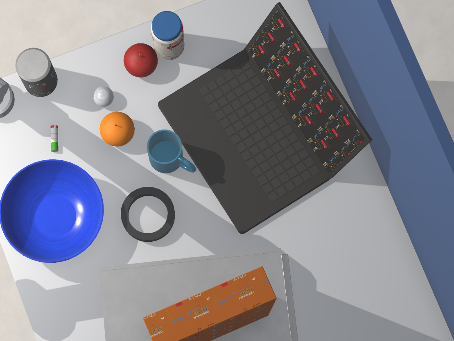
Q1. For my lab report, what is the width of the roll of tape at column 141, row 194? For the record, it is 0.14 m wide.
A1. 0.14 m

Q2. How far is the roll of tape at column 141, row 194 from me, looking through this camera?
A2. approx. 3.43 m

